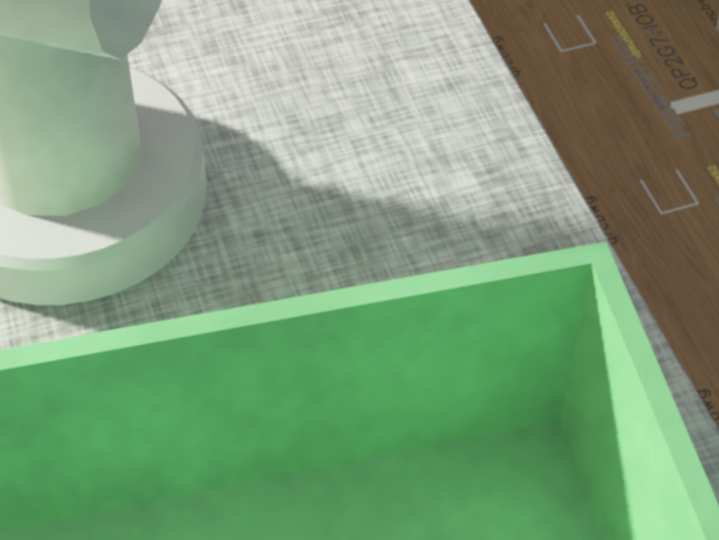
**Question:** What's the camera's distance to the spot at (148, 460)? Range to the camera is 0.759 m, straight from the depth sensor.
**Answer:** 0.759 m

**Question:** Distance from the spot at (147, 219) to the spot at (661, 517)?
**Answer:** 0.339 m

